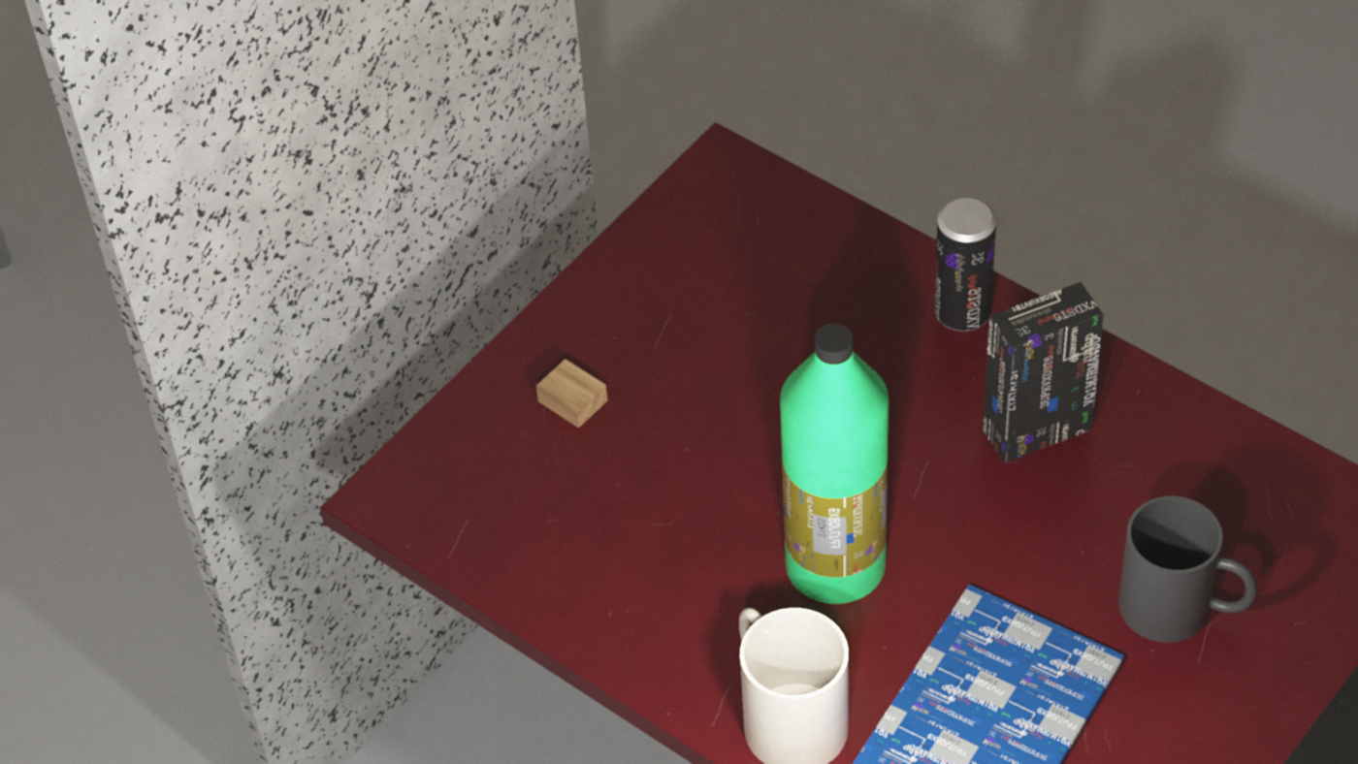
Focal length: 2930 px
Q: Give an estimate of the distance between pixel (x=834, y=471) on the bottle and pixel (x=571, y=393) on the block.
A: Looks like 0.36 m.
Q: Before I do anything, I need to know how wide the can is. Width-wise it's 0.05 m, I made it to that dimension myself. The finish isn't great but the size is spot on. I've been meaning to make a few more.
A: 0.05 m
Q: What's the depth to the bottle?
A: The depth is 2.32 m.
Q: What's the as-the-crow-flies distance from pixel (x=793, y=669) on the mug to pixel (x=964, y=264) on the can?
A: 0.41 m
